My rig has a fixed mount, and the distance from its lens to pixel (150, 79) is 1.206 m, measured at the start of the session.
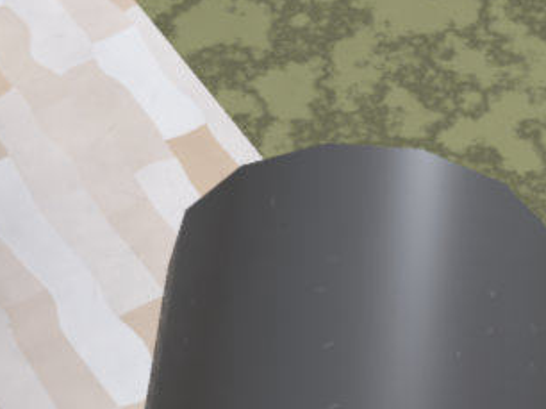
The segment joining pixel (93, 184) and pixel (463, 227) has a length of 0.661 m.
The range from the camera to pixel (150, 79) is 1.206 m.
